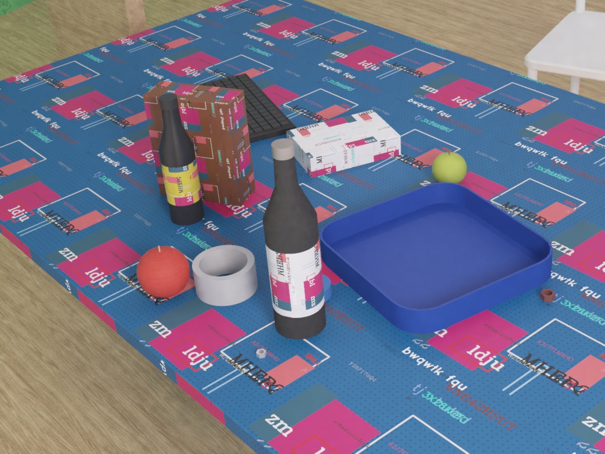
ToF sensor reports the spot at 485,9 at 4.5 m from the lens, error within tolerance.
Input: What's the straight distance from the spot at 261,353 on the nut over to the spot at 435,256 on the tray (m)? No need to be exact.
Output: approx. 0.3 m
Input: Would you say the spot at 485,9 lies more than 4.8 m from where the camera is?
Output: no
